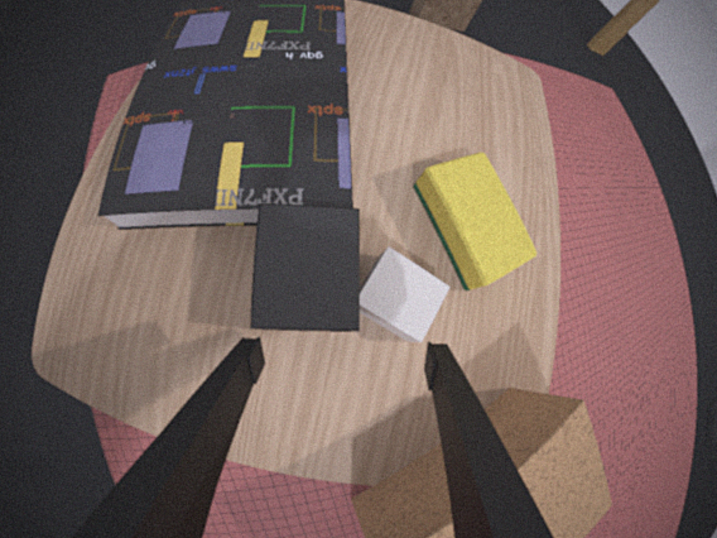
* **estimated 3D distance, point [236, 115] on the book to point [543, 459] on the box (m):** 0.273
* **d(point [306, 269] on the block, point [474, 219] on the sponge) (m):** 0.114
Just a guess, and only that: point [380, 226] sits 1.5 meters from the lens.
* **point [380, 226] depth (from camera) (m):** 0.212
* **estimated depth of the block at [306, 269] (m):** 0.156
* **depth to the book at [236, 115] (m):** 0.179
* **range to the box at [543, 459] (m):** 0.123
